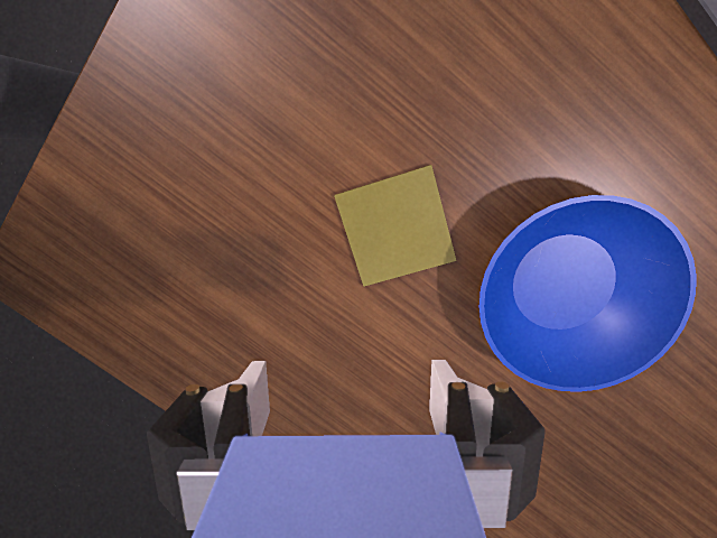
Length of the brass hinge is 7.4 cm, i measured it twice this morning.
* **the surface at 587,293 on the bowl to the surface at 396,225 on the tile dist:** 13.6 cm
